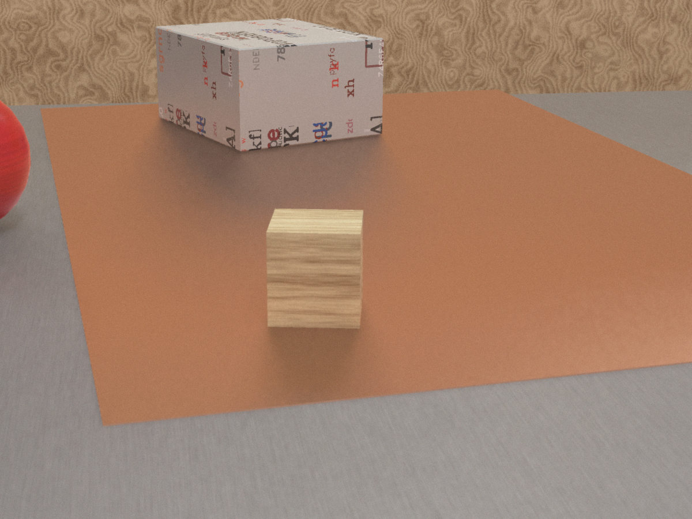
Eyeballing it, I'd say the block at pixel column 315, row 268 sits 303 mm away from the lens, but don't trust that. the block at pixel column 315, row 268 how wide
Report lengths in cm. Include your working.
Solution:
Depth ~ 40.1 cm
Edges: (267, 268), (362, 269)
Apparent size = sqrt((362 - 267)**2 + (269 - 268)**2) = 95 px
Focal length ~ 1220 px
Real size = depth * apparent size / focal length = 40.1 * 95 / 1220 = 3.1 cm
